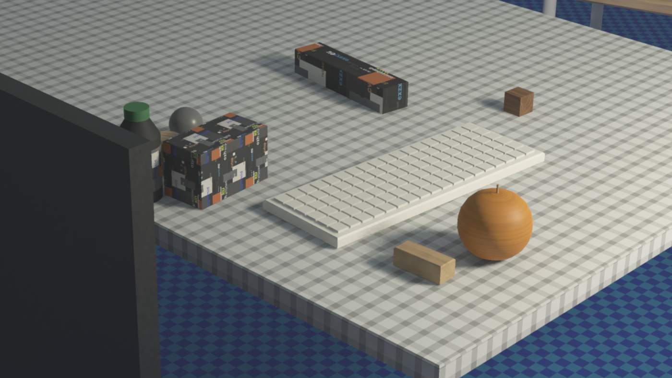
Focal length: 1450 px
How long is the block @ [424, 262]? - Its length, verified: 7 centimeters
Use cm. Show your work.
Physical span = 7.0 cm, as given
There's nothing to calculate: the length is 7.0 cm.
